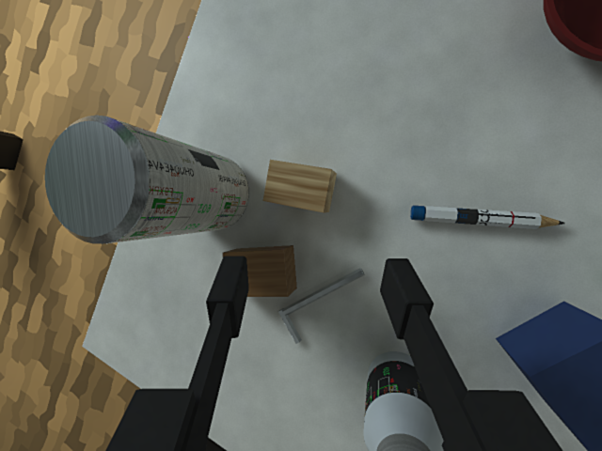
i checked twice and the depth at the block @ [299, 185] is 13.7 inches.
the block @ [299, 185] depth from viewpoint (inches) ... 13.7
